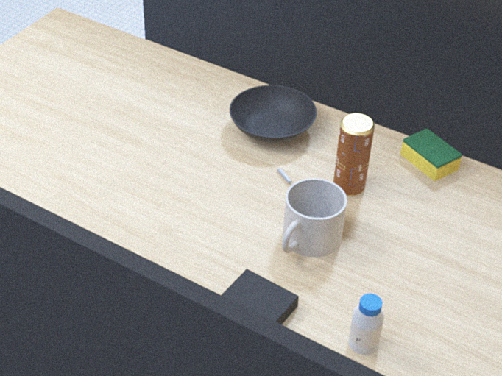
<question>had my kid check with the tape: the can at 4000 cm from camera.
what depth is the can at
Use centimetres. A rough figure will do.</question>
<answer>4000 cm can't be right. It looks like about 139 cm.</answer>
